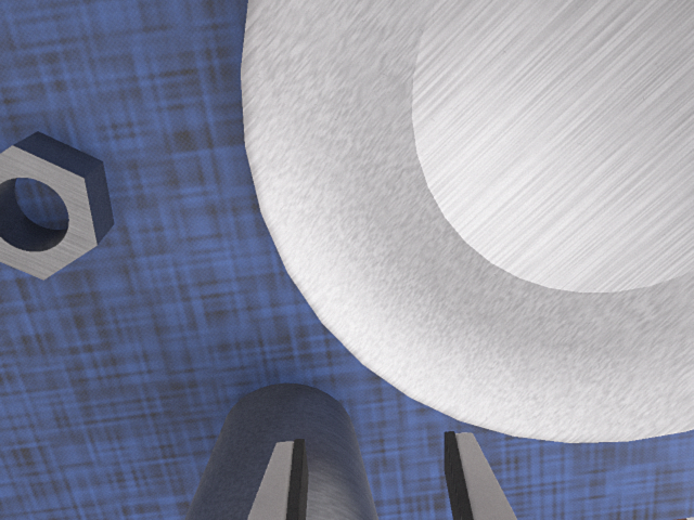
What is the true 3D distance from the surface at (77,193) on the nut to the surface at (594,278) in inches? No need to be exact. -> 7 inches
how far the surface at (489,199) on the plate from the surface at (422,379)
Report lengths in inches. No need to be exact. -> 3 inches
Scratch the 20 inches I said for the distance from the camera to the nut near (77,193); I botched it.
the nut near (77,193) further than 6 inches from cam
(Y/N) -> Y
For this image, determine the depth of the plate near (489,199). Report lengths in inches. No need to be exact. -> 9 inches
